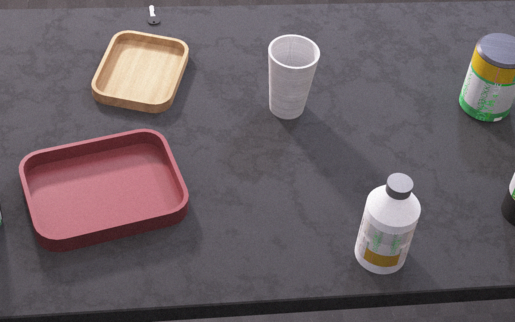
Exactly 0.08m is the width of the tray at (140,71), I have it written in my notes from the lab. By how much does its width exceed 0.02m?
0.06m.
